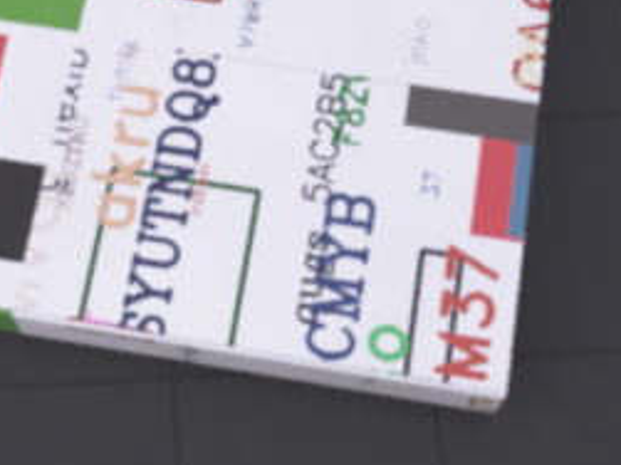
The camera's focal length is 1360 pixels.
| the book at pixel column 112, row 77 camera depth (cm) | 28.6 |
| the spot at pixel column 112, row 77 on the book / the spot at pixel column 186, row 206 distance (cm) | 3.3 |
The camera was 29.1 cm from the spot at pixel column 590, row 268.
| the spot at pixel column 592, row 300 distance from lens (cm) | 28.9 |
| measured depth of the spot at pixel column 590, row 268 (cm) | 29.1 |
